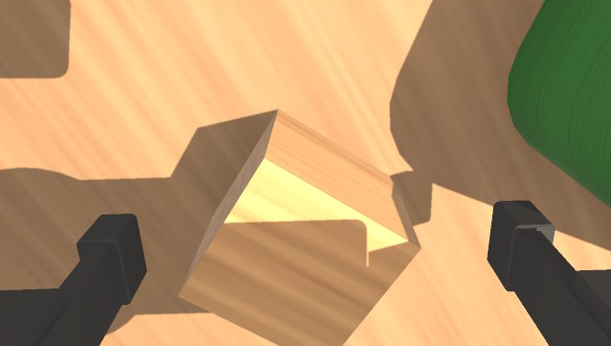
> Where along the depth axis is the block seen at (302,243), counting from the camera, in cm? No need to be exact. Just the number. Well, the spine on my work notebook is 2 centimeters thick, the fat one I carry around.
12
